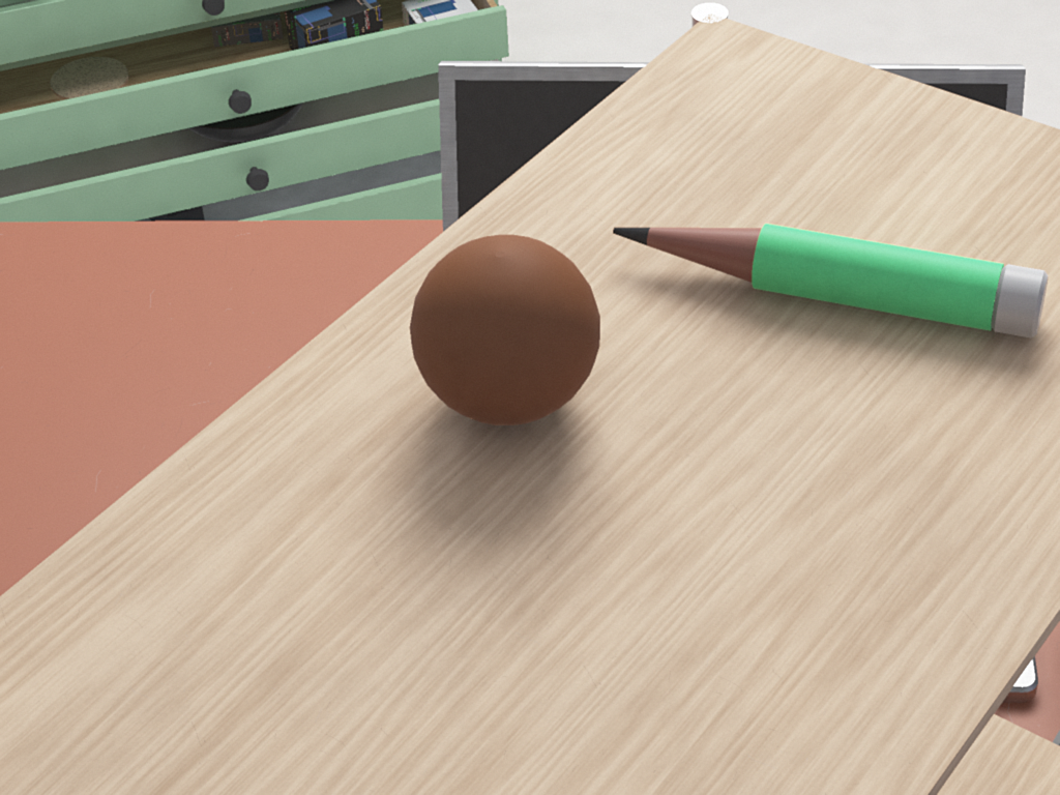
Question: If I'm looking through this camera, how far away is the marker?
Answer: 474 mm.

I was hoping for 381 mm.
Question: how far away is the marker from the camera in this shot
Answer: 474 mm.

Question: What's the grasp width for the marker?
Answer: 16 mm.

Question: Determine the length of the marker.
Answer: 105 mm.

